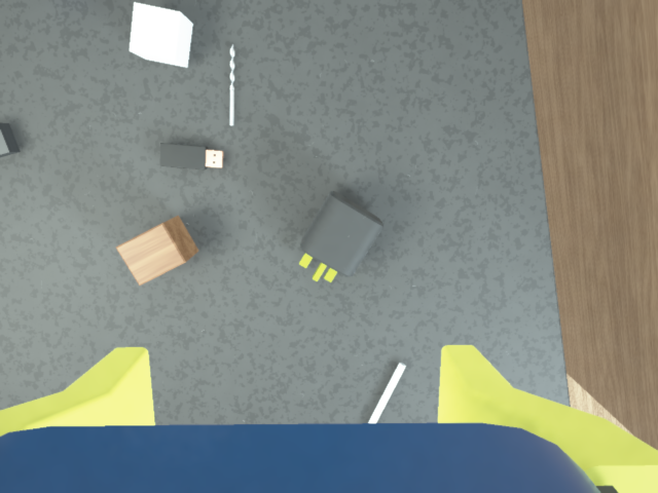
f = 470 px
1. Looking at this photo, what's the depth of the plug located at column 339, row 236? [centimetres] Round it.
33
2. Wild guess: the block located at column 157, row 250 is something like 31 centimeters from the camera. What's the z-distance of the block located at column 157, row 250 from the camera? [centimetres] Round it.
33
